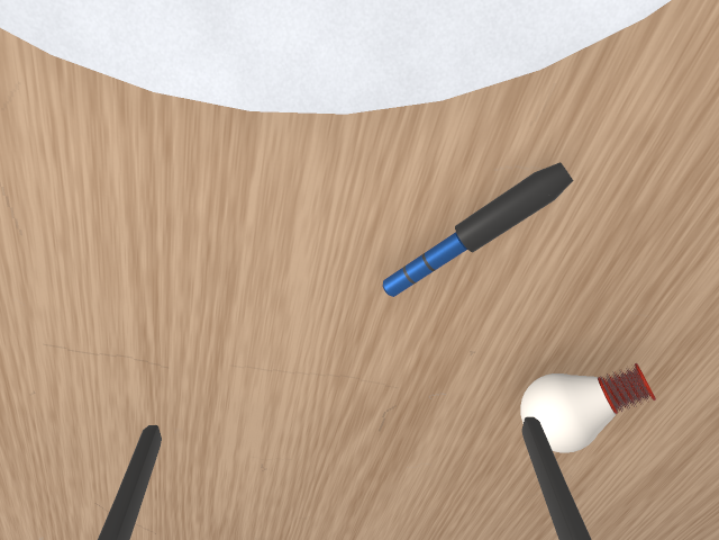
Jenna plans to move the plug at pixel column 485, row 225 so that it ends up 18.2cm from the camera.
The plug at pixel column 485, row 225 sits 15.7cm from the camera.
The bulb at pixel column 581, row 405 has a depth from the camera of 18.6cm.
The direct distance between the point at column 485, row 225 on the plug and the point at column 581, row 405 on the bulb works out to 7.6cm.
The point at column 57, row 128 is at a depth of 15.1cm.
